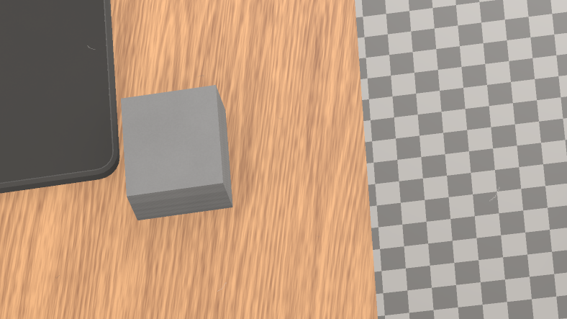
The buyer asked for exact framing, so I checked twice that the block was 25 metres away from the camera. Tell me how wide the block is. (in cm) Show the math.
25 metres can't be right, so I'll go by the picture.
Distance ≈ 156.2 cm
Edges: (124, 159), (227, 145)
Apparent size = √((227 - 124)² + (159 - 145)²) = 104 px
Focal length ≈ 3510 px
True size = distance · apparent size / focal length = 156.2 · 104 / 3510 = 4.6 cm
